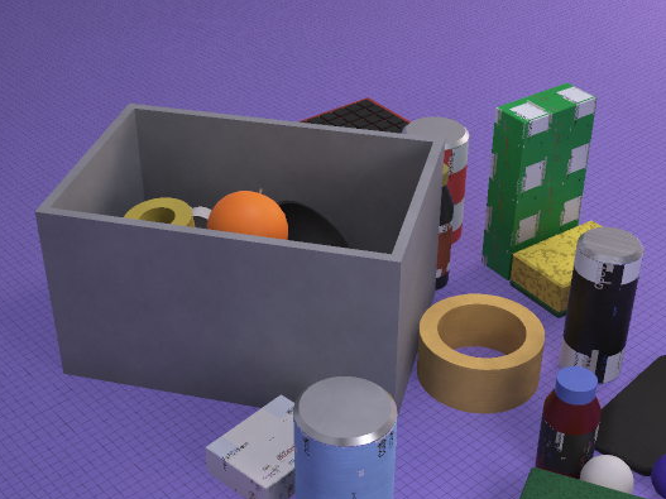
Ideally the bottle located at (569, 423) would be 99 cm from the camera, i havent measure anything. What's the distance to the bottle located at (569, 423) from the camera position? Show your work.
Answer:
Real size ≈ 4.2 cm
Opposite edges: (542, 416), (598, 426)
Size in pixels = √((598 - 542)² + (426 - 416)²) = 57 px
Focal length ≈ 1140 px
Depth = focal length × real size / size in pixels = 1140 × 4.2 / 57 = 84.0 cm
